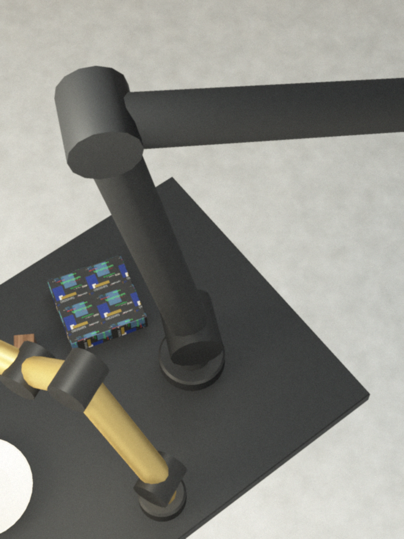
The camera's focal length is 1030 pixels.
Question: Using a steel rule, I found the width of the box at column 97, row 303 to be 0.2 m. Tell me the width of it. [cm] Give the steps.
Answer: Real size = 20.0 cm (as stated)
Answer: 20.0 cm
